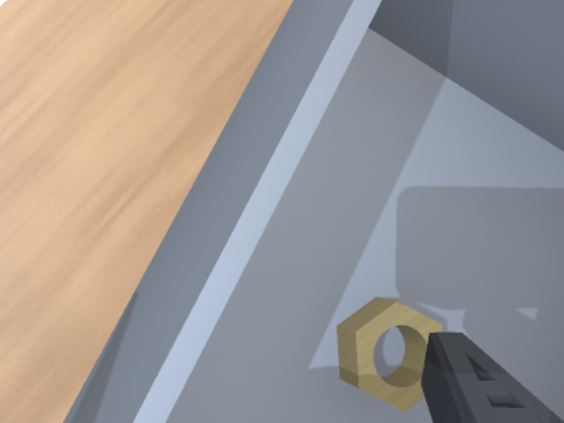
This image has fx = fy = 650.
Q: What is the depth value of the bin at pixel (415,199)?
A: 202 millimetres
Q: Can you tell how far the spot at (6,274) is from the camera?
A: 169 millimetres
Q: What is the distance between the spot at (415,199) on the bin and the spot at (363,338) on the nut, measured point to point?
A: 48 millimetres
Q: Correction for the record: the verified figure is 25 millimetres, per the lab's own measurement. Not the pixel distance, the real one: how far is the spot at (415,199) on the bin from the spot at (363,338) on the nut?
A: 25 millimetres
